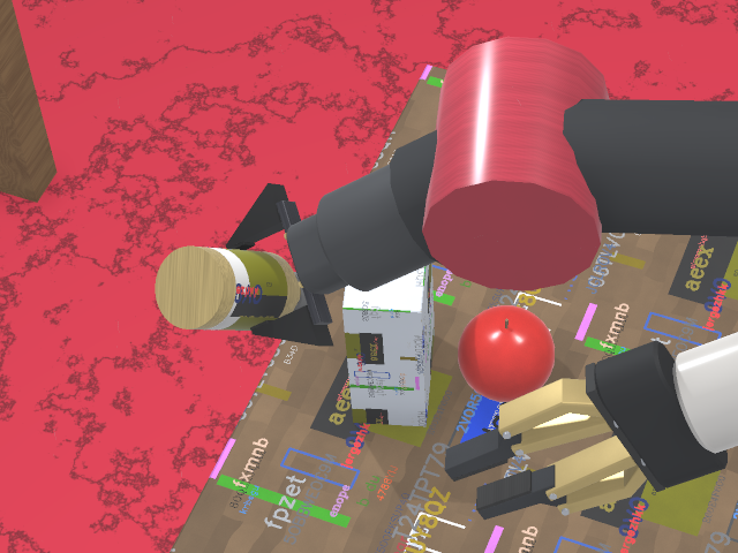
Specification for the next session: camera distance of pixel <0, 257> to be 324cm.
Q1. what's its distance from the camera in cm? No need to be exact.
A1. roughly 280cm

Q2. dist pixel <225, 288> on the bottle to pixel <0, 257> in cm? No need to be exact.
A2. roughly 156cm

